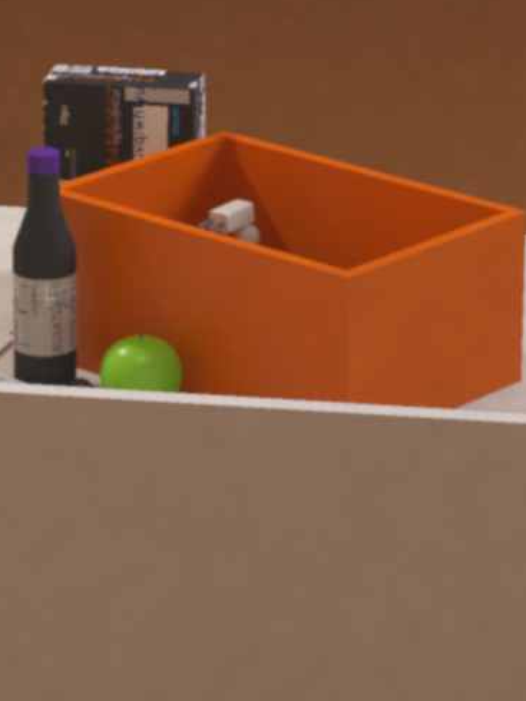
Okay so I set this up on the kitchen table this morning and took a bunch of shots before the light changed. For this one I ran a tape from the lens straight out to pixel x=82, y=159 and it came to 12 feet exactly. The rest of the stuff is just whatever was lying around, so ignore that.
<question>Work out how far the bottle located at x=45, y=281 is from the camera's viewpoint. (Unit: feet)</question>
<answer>11 feet</answer>
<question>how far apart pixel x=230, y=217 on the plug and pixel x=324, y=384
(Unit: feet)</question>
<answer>1 foot</answer>
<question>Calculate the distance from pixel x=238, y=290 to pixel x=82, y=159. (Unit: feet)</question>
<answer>1 foot</answer>
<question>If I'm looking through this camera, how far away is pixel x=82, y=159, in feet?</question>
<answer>12 feet</answer>
